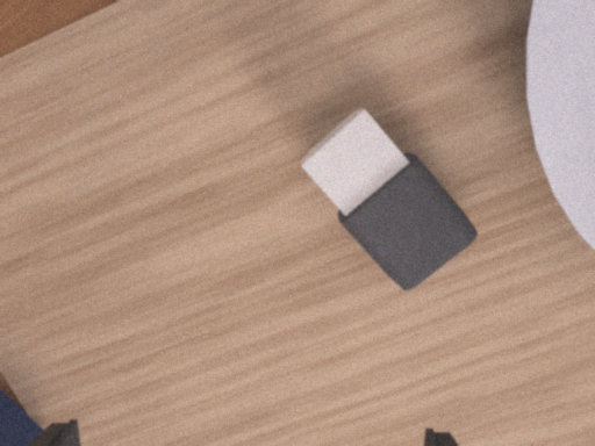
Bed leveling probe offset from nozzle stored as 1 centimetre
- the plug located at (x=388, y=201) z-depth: 12.7 centimetres
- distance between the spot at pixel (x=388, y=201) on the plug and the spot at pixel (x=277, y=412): 8.2 centimetres
